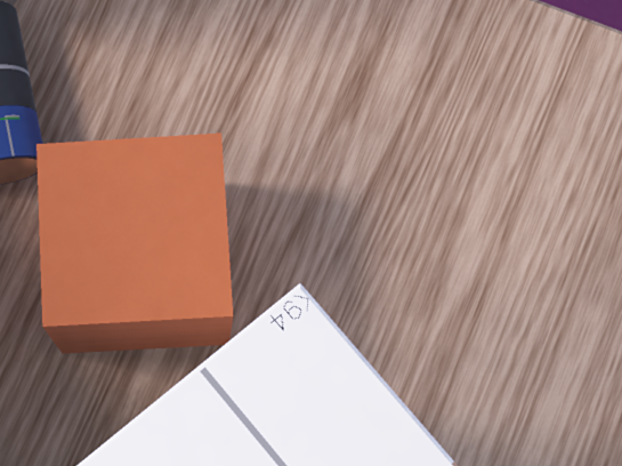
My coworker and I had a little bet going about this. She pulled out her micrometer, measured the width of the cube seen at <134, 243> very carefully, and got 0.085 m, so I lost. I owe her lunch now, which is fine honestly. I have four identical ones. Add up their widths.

0.34 m

